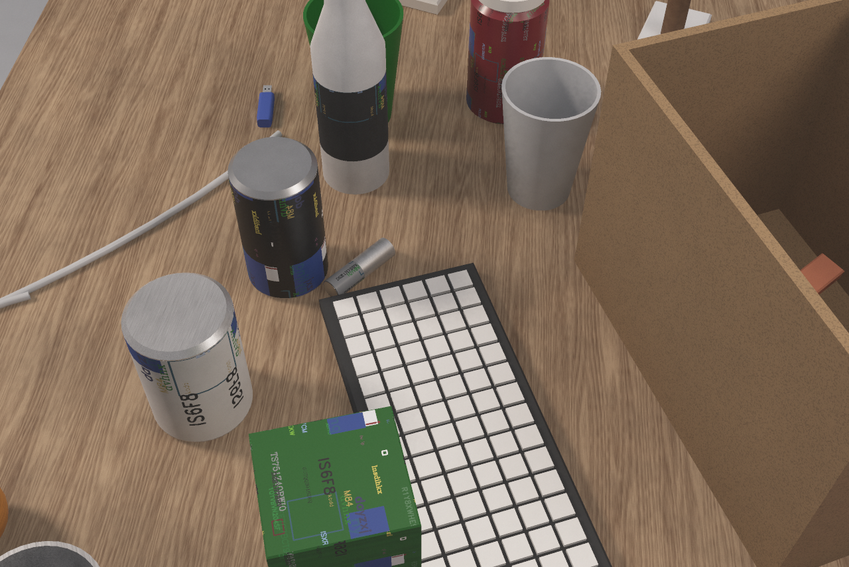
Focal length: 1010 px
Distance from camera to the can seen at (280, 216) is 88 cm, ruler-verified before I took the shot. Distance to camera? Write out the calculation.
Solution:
Distance from the camera = 88.0 cm (given)
Answer: 88.0 cm
